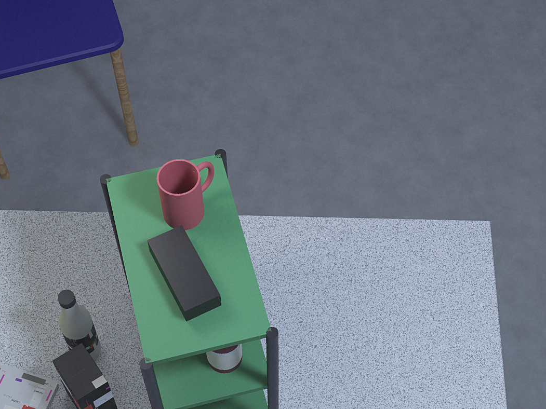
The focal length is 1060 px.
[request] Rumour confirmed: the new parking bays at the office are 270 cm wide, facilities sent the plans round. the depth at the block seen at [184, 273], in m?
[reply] That's 1.65 m.
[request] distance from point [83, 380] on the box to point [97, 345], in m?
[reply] About 0.16 m, straight-line.
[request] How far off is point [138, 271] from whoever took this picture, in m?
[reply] 1.69 m.
